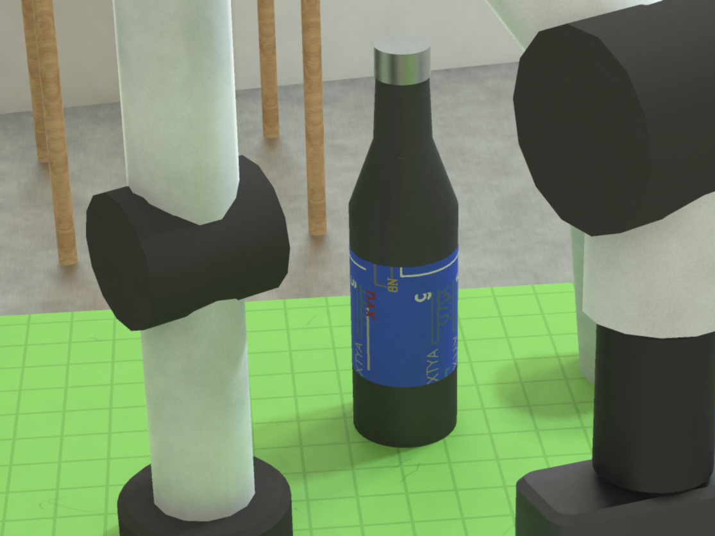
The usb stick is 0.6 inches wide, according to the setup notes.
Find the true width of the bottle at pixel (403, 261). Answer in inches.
About 2.3 inches.
